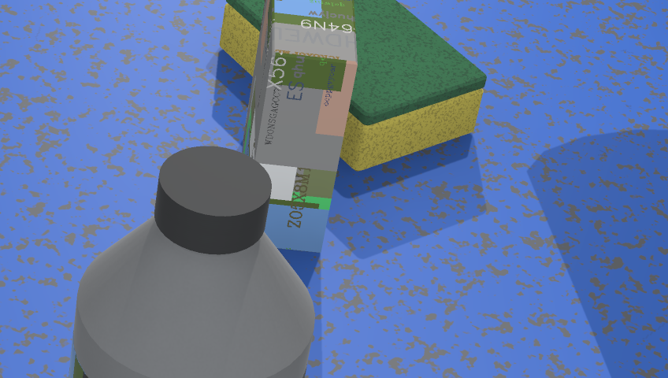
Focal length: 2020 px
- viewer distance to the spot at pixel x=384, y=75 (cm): 79
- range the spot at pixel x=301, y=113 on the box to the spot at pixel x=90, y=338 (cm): 18
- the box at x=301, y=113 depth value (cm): 70
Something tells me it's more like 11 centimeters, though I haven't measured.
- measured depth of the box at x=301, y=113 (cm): 70
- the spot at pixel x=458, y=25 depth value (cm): 88
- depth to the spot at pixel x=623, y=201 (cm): 80
